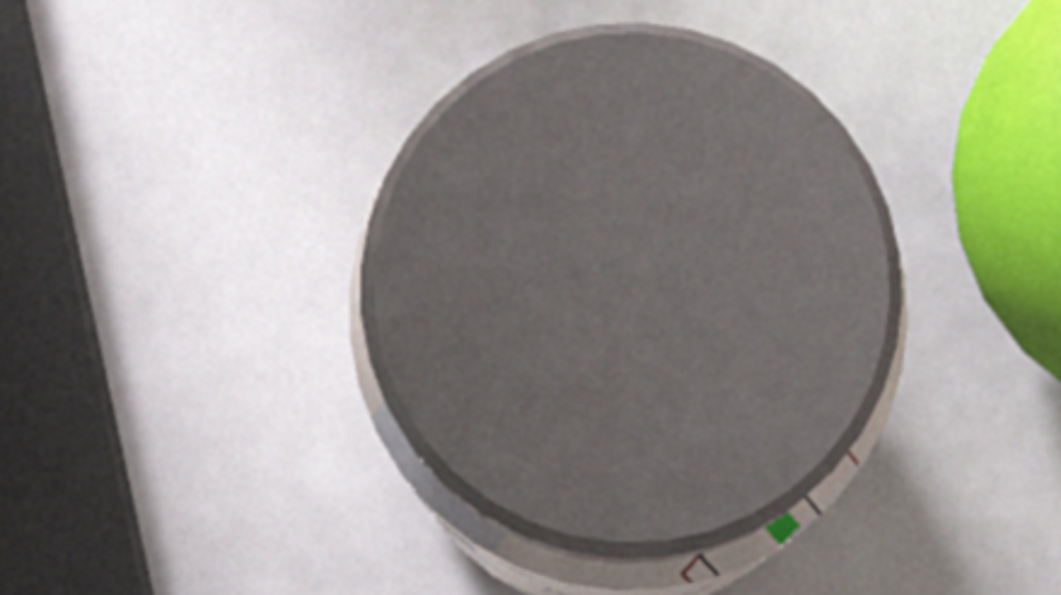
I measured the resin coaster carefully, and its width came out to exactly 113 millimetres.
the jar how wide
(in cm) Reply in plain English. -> About 7.7 cm across.
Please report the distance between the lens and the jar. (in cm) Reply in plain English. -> 30.9 cm.
